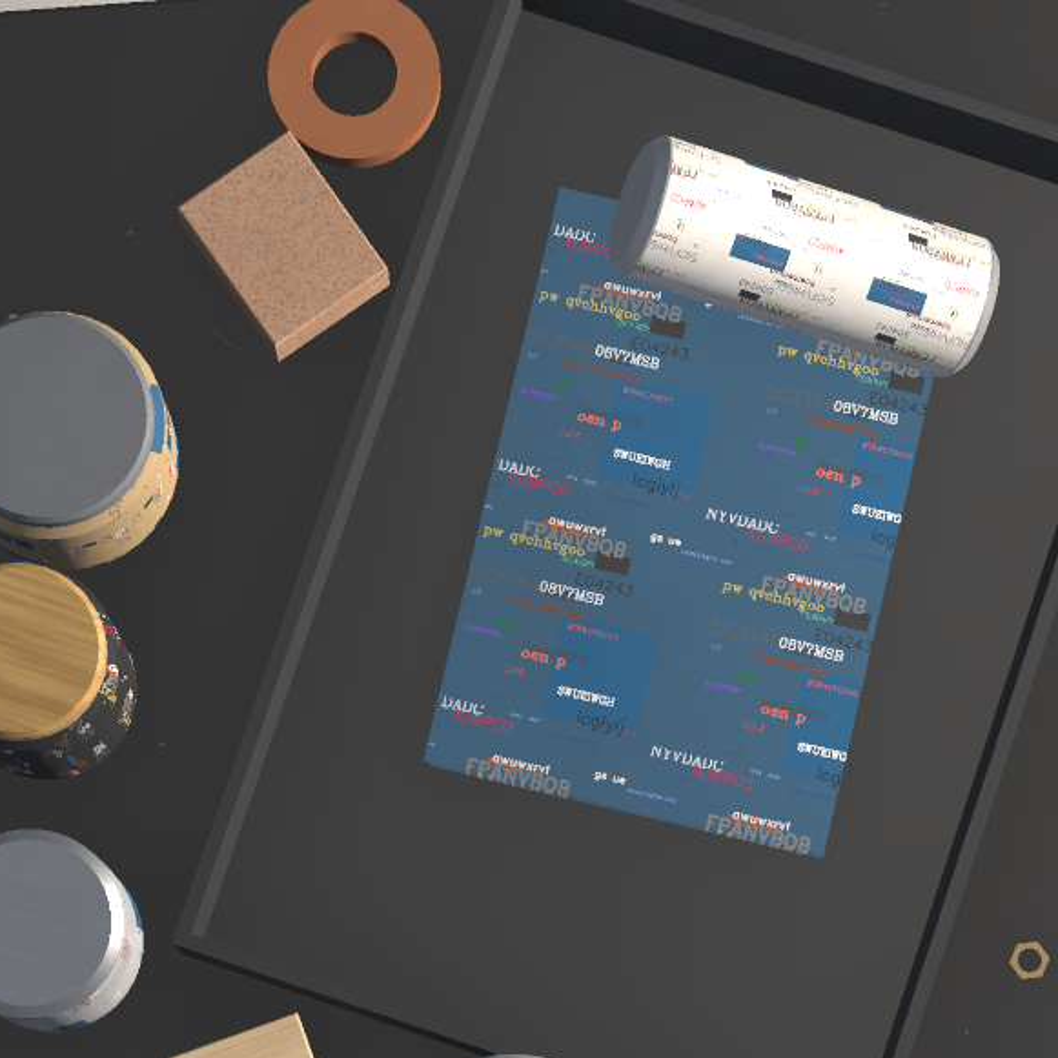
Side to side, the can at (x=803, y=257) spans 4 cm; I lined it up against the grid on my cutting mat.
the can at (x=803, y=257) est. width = 4 cm.
